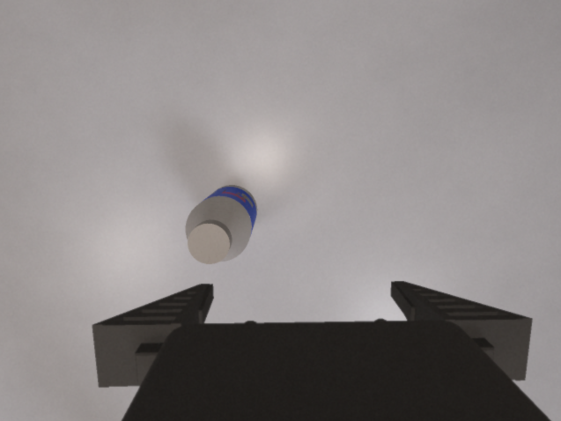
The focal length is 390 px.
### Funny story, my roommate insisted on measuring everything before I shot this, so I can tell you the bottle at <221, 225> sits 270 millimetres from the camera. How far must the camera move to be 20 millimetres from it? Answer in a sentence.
That would be 250 millimetres.

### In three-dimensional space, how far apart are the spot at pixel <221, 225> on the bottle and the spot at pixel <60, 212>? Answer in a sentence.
I get 218 millimetres.

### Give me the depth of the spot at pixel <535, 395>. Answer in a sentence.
The camera is 429 millimetres from the spot at pixel <535, 395>.

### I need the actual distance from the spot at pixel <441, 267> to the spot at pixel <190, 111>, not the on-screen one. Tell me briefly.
Straight line: 296 millimetres.

